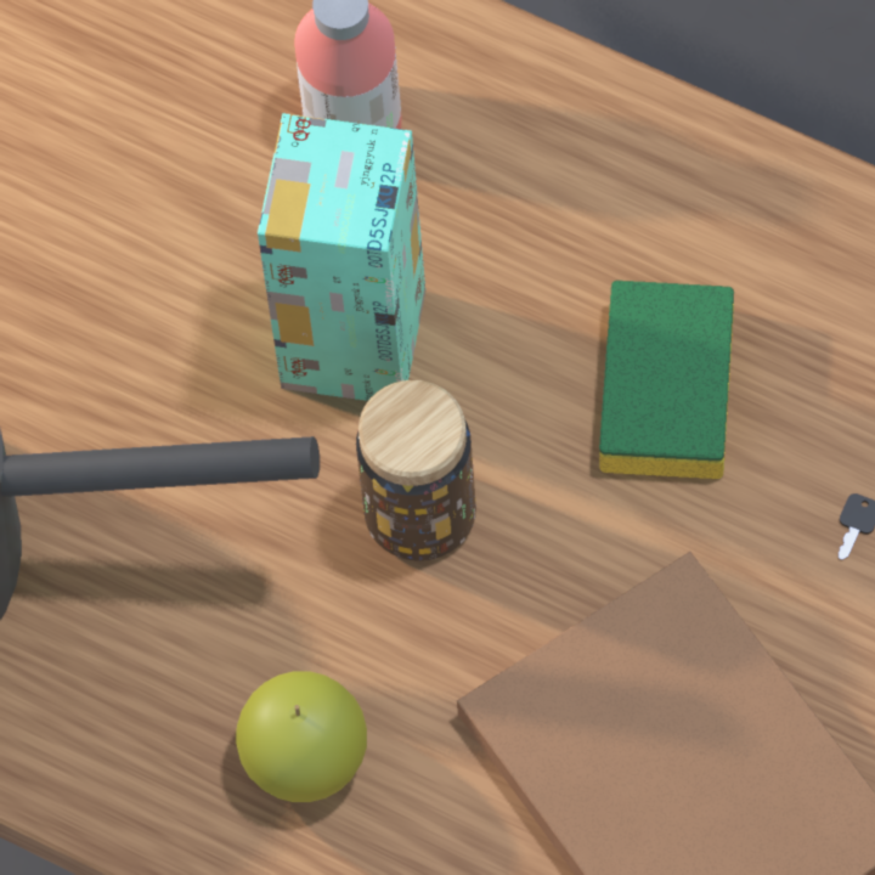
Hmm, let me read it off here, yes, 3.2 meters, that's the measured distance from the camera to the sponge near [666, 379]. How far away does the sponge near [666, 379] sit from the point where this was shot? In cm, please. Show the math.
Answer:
Depth = 320.0 cm (from the question)
Answer: 320.0 cm
